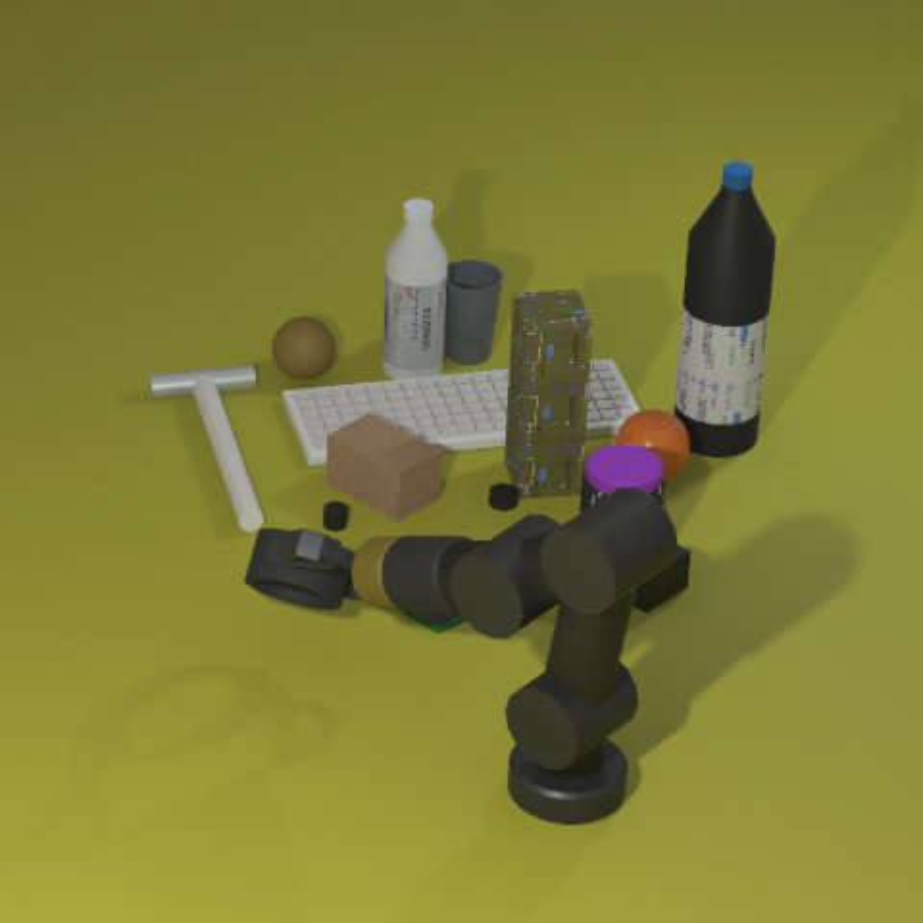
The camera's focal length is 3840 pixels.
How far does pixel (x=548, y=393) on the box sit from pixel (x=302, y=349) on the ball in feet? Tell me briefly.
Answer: I'd say 1.1 ft.
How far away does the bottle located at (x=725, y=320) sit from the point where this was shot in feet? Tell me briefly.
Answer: The bottle located at (x=725, y=320) sits about 12.6 ft away.
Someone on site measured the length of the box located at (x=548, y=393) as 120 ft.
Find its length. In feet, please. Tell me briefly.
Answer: Roughly 0.7 ft. The 120 ft figure must have the wrong number or unit.
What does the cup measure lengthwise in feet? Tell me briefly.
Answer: Estimated 0.4 ft.
